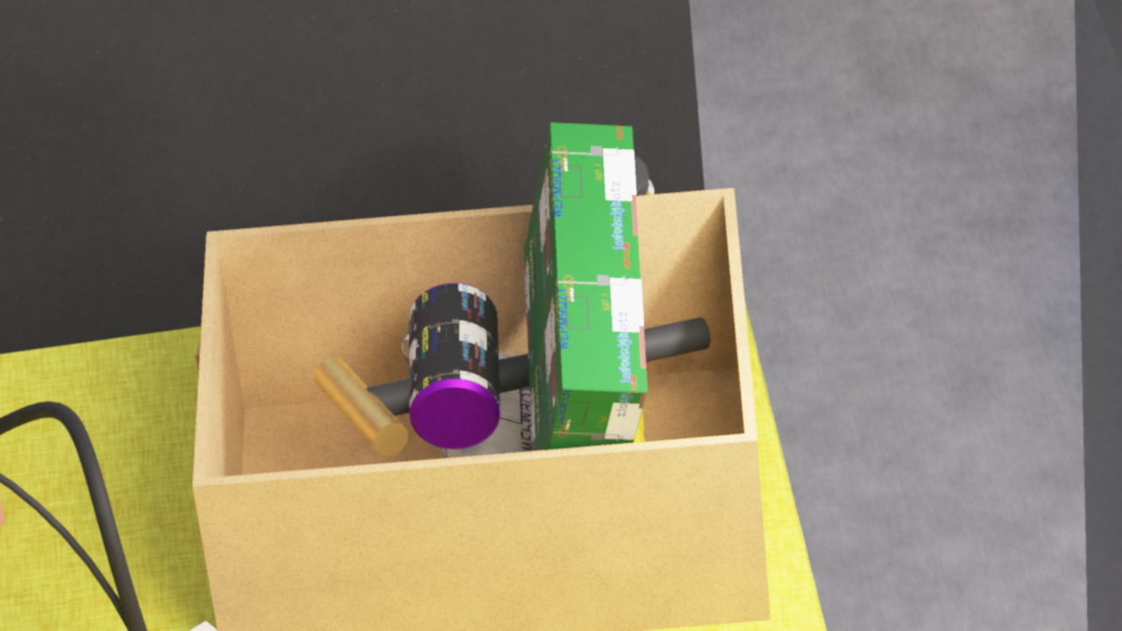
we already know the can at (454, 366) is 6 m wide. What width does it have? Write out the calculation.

6 m can't be right, so I'll go by the picture.
Depth ~ 342.7 cm
Edges: (409, 366), (498, 366)
Apparent span = 498 - 409 = 89 px
Focal length ~ 4700 px
Real span = depth * apparent span / focal length = 342.7 * 89 / 4700 = 6.5 cm
